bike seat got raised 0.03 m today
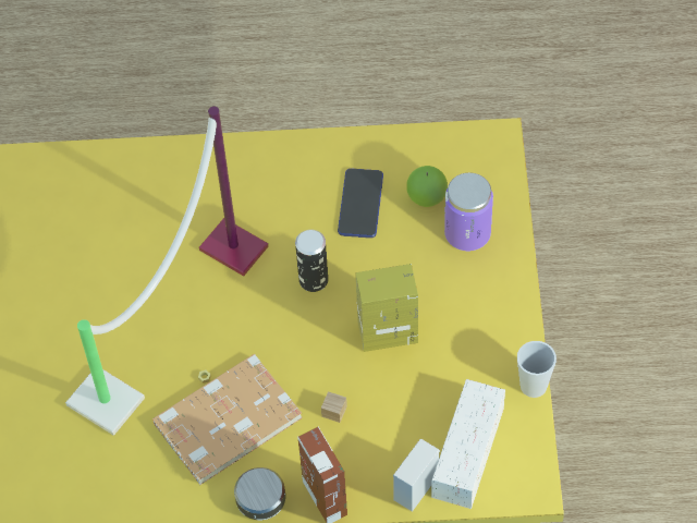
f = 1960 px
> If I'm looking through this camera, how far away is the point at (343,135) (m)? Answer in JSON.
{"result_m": 3.7}
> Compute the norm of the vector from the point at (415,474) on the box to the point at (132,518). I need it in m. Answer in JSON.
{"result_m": 0.49}
